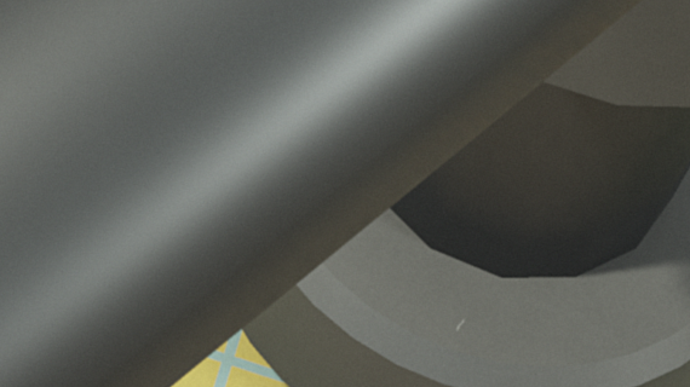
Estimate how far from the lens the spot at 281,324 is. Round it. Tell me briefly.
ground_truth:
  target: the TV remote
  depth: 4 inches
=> It's roughly 27 inches from the lens.
